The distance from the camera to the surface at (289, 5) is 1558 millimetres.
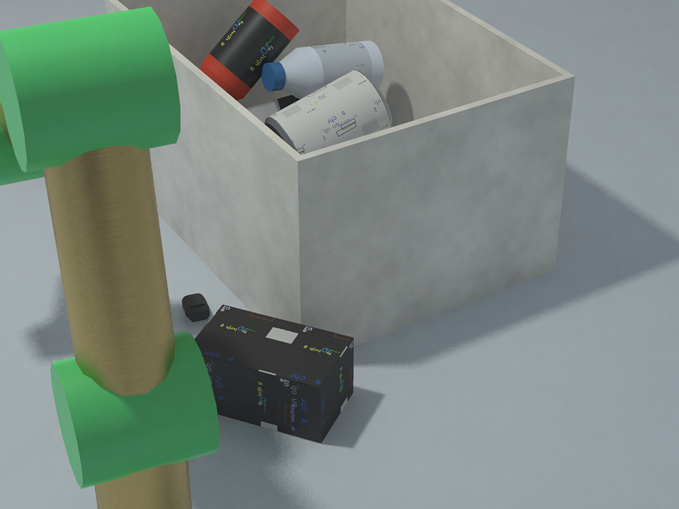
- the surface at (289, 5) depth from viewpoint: 1558 millimetres
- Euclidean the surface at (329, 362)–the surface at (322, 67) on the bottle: 397 millimetres
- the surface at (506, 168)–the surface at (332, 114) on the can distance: 176 millimetres
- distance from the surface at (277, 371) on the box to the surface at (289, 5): 544 millimetres
